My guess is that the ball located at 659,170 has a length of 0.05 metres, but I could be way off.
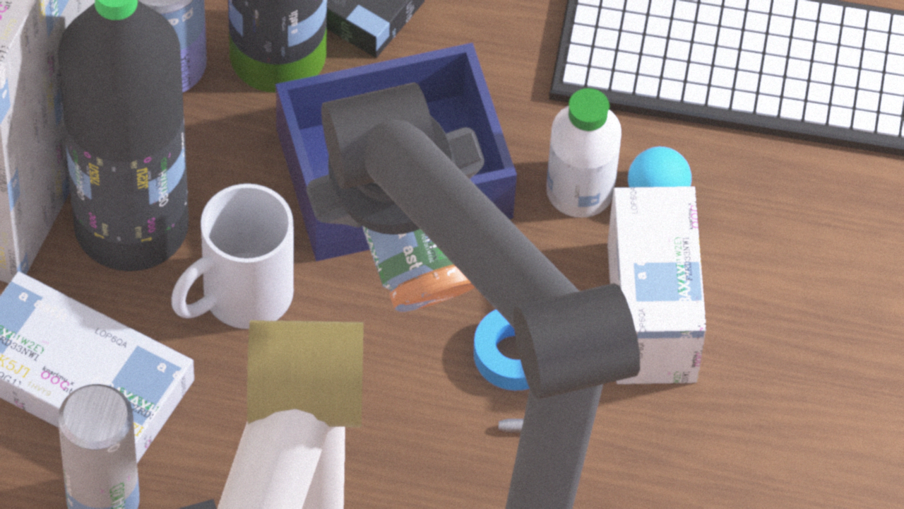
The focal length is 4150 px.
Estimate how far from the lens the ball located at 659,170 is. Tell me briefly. Relative to the camera, the ball located at 659,170 sits at a depth of 3.16 metres.
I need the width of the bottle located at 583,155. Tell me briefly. The true width of the bottle located at 583,155 is 0.05 metres.
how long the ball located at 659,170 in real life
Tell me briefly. Along its longest axis, the ball located at 659,170 measures 0.04 metres.
